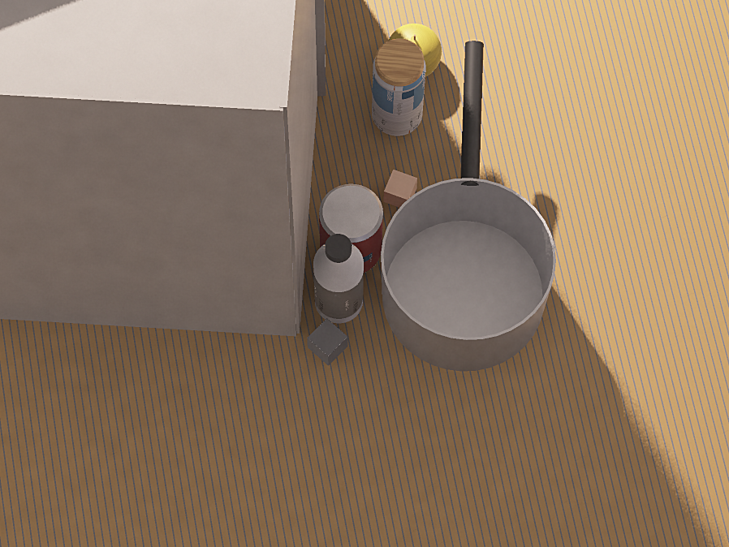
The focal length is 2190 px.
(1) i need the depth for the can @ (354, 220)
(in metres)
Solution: 2.52 m
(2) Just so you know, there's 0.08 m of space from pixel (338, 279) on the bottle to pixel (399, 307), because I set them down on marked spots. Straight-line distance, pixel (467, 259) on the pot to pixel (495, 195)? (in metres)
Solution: 0.11 m
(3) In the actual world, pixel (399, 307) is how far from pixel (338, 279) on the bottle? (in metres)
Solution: 0.08 m
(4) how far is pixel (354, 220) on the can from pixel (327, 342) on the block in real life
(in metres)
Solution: 0.16 m
